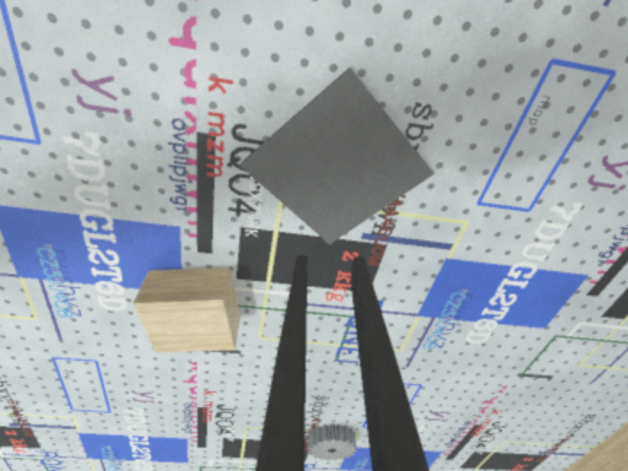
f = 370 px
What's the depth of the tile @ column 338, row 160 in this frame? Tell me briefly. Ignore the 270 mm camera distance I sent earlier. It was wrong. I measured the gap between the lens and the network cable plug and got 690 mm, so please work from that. About 221 mm.
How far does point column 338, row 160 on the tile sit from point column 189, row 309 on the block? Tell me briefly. Straight line: 143 mm.
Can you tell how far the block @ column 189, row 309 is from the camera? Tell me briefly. Somewhere near 259 mm.
